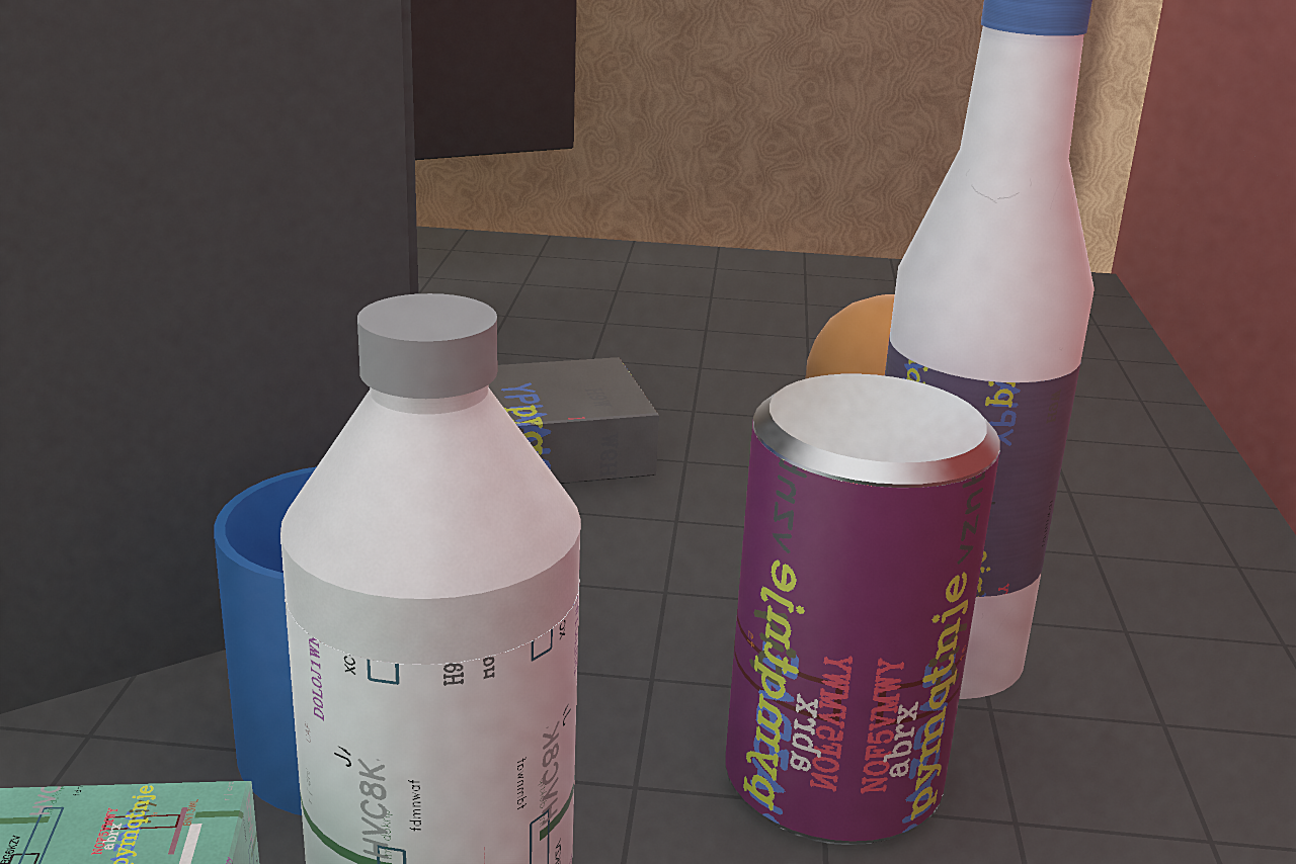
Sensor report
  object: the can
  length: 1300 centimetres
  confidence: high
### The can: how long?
1300 centimetres can't be right. It looks like about 13.3 centimetres.

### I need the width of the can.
approx. 6.3 centimetres

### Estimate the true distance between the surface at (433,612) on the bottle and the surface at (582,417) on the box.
approx. 29.7 centimetres

